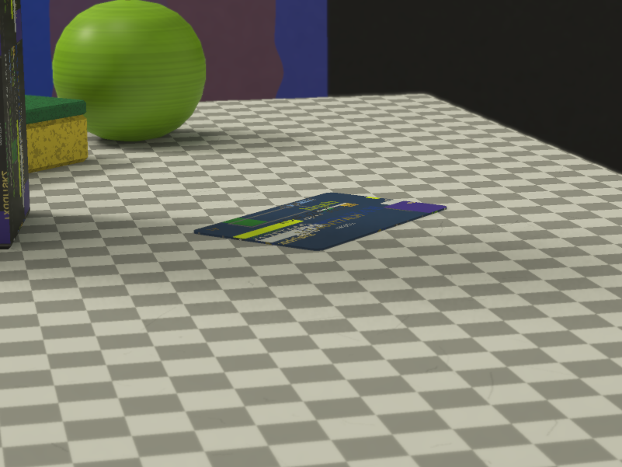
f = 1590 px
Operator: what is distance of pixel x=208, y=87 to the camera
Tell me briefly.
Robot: About 119.5 cm.
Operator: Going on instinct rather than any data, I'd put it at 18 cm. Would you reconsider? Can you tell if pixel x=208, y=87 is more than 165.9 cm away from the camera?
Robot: No.
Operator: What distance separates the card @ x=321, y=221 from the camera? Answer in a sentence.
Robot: I'd estimate 56.5 cm.
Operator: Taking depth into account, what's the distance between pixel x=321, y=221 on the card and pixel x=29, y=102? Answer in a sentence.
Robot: I get 18 cm.
